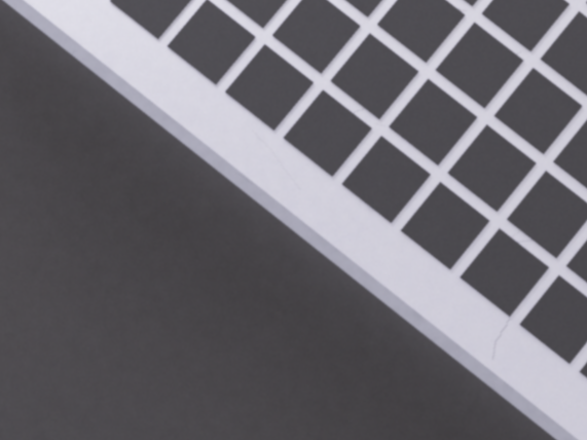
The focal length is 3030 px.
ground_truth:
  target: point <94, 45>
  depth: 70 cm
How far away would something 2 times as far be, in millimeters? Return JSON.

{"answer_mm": 1400}

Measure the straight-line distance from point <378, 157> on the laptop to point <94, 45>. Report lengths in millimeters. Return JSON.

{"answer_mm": 71}

